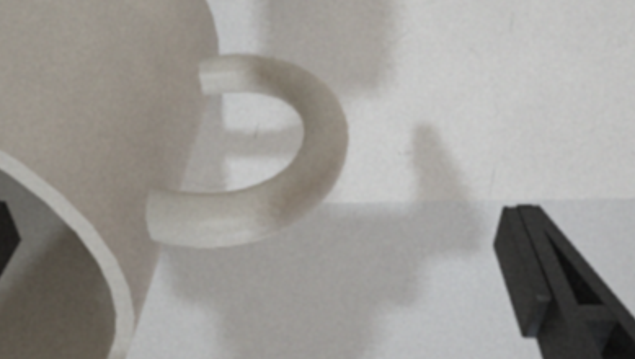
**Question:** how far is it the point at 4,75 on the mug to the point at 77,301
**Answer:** 6.8 cm

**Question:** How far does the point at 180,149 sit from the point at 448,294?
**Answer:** 14.7 cm

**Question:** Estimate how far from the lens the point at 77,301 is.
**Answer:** 14 cm

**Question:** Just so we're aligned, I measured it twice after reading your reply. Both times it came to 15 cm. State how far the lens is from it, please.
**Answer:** 15 cm

